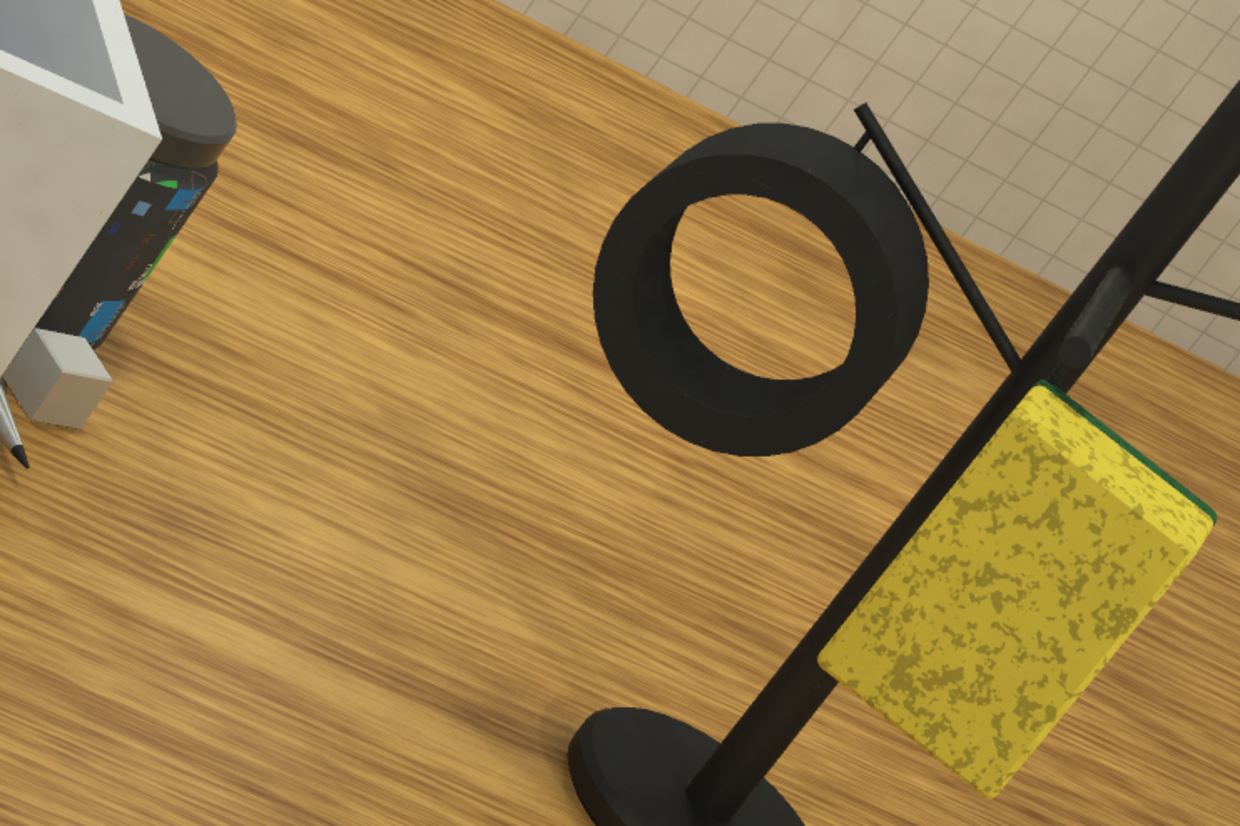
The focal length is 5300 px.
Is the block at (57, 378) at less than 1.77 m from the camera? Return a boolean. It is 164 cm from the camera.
True
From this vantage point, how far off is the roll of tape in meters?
1.61
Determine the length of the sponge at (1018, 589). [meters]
0.1
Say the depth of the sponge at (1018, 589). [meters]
1.4
